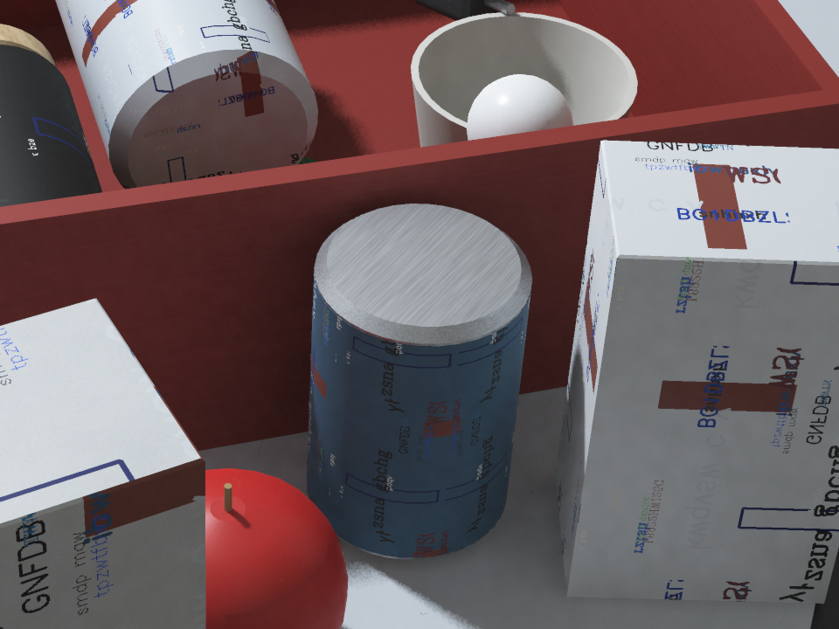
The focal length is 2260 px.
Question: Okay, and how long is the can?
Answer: I'd say 12.6cm.

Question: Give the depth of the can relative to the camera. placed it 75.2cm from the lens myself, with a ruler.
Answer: The camera is 75.2cm from the can.

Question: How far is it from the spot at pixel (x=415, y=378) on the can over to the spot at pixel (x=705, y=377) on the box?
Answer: I get 9.6cm.

